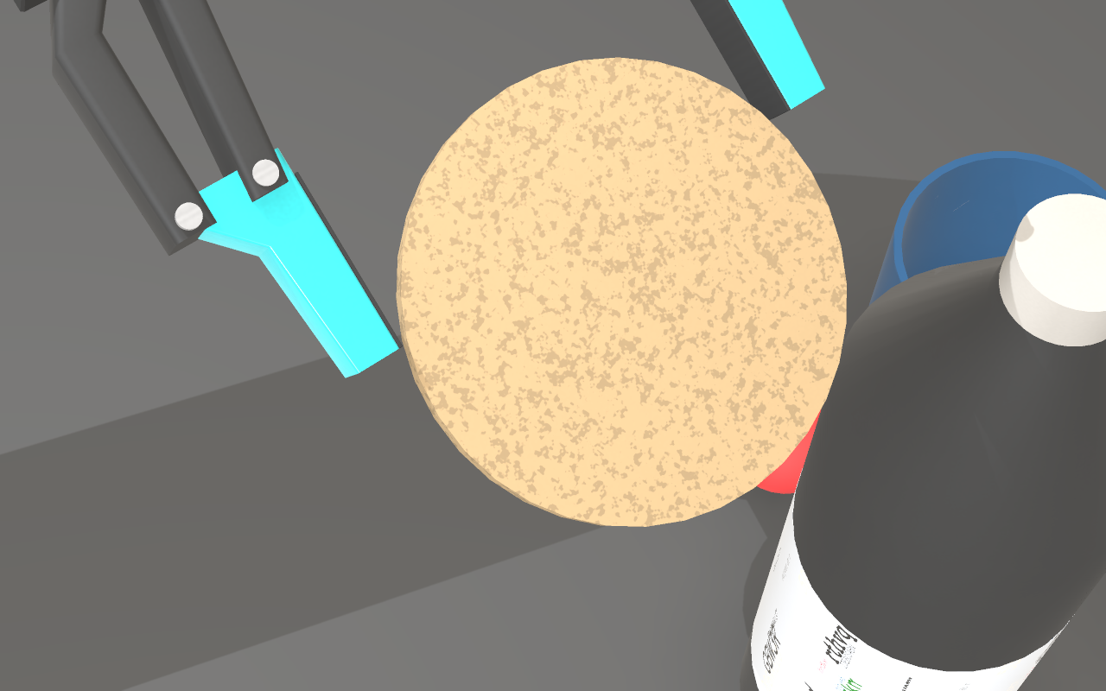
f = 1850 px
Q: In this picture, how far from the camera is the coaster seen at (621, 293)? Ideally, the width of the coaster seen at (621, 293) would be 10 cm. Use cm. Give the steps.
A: Actual size ≈ 8.7 cm
Edges: (422, 393), (821, 193)
Size in the image = √((821 − 422)² + (393 − 193)²) = 446 px
Distance from the camera = focal length × actual size / size in the image = 1850 × 8.7 / 446 = 36.1 cm
